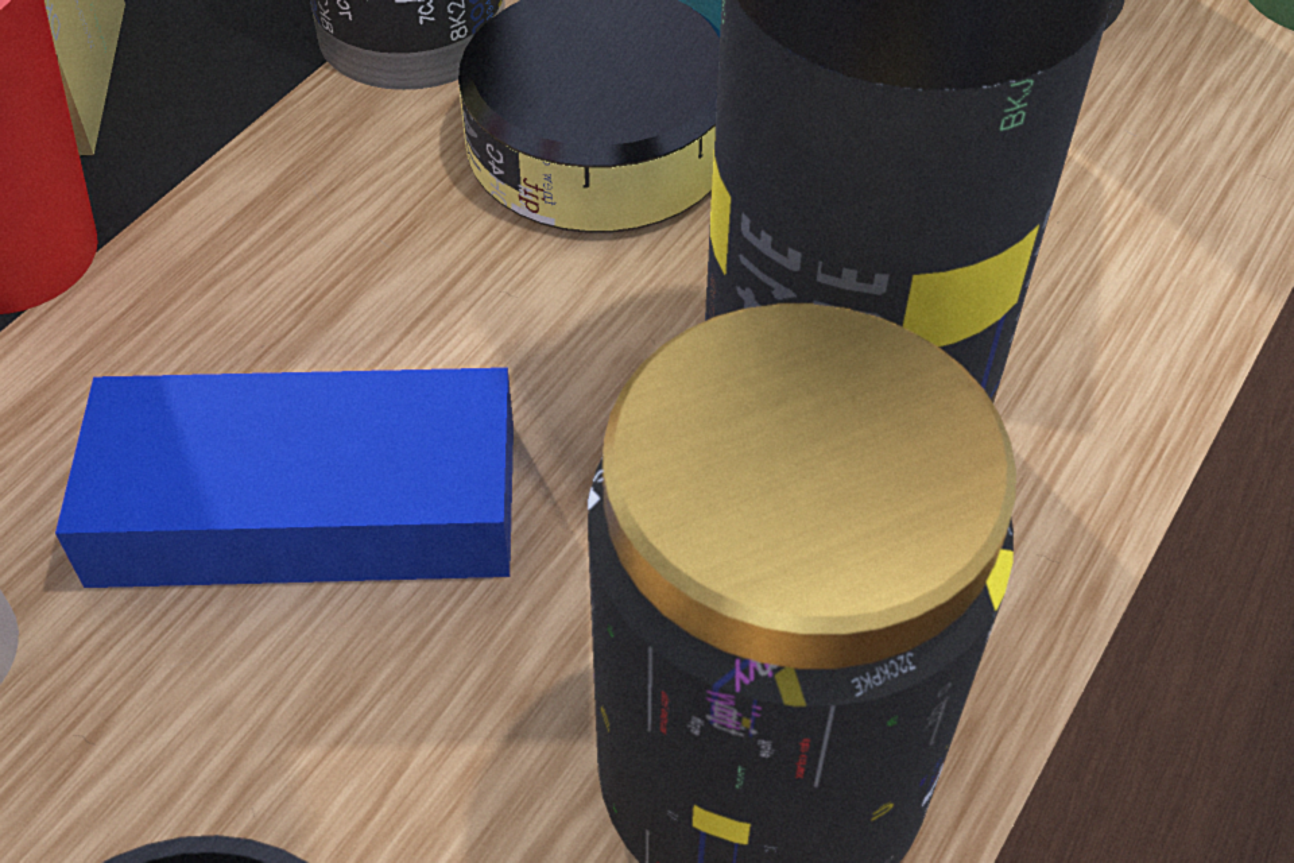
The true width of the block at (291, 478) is 5.5 cm.
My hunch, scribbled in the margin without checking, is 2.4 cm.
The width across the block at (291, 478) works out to 5.5 cm.
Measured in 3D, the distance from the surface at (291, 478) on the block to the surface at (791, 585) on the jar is 17.5 cm.
